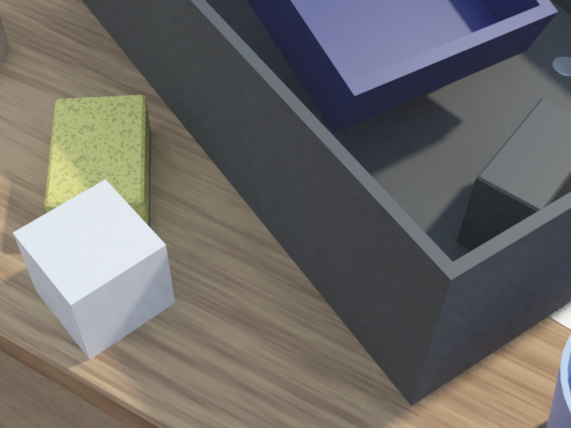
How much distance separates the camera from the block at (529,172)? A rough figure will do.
Roughly 46 cm.

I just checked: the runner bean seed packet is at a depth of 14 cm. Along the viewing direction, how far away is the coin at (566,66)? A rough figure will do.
About 59 cm from the camera.

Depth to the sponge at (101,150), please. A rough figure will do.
It's roughly 50 cm from the lens.

